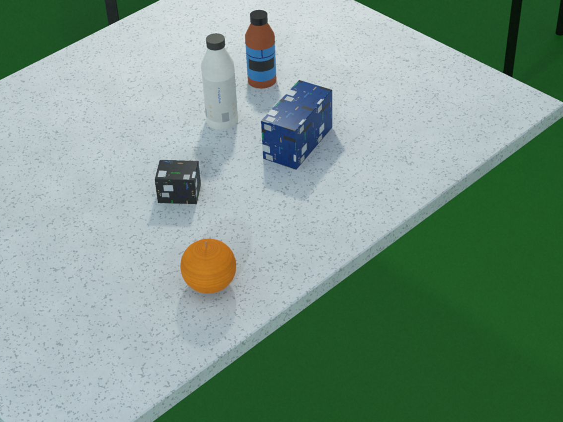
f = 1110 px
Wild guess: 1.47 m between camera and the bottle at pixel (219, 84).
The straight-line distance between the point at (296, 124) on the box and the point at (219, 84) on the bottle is 0.15 m.
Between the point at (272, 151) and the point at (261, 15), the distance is 0.25 m.
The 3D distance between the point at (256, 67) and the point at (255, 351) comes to 0.85 m.
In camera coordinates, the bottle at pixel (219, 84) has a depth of 1.77 m.
